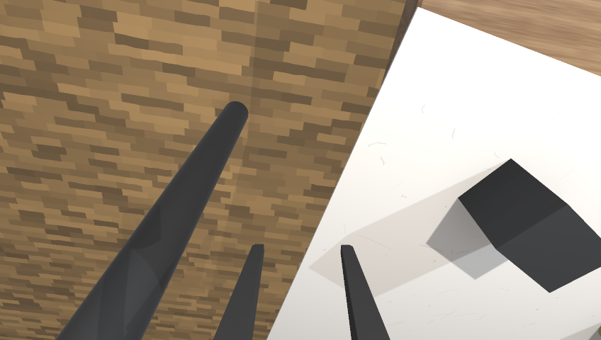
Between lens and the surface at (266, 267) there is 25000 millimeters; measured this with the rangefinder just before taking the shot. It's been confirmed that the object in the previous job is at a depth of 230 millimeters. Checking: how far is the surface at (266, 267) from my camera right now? 25000 millimeters can't be right. It looks like about 1509 millimeters.
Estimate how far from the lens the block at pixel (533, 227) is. 176 millimeters
